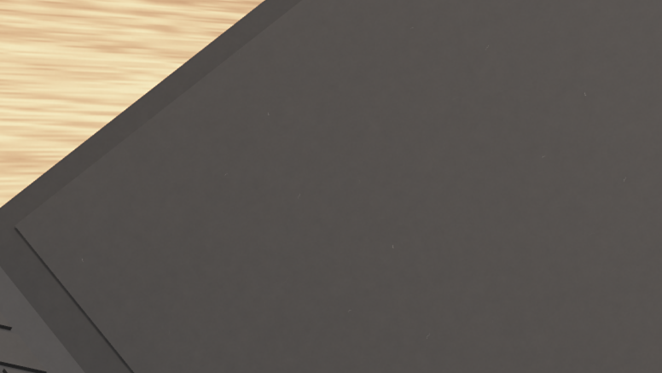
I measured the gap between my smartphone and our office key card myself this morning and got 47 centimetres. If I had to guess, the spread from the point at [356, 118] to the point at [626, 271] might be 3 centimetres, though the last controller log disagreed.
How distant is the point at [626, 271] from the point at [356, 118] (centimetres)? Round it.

About 9 centimetres.

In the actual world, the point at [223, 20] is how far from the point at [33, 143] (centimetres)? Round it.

About 25 centimetres.

